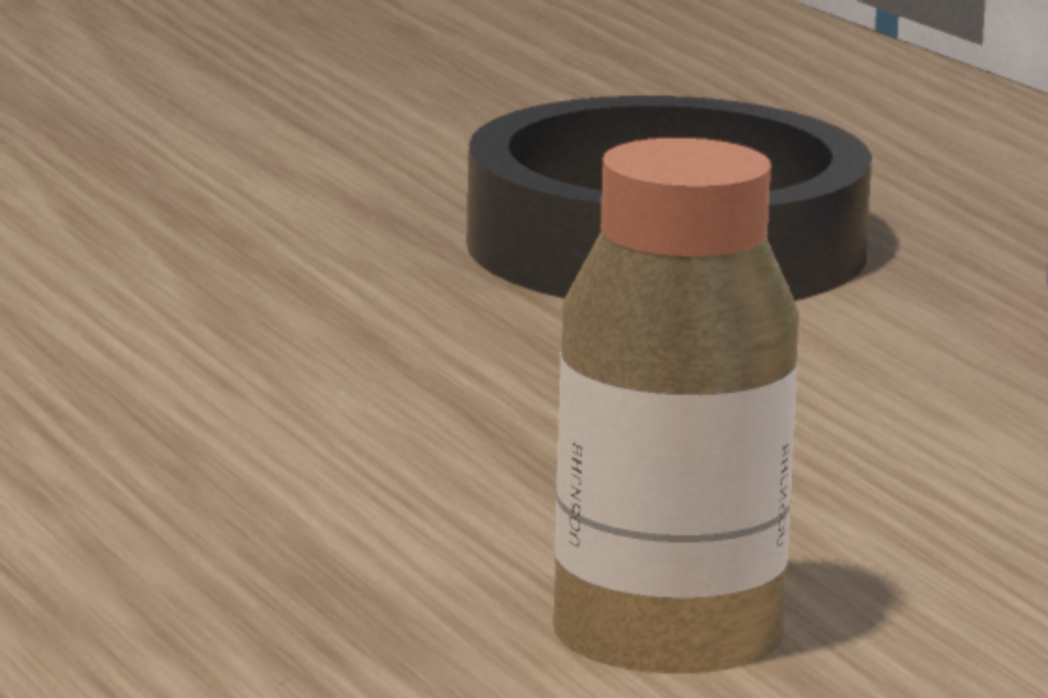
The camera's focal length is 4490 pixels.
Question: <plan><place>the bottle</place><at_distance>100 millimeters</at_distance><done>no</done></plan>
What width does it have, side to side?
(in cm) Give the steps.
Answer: Depth ≈ 81.2 cm
Endpoints: (560, 401), (794, 410)
Size in pixels = √((794 − 560)² + (410 − 401)²) = 234 px
Actual size = depth × size in pixels / focal length = 81.2 × 234 / 4490 = 4.2 cm
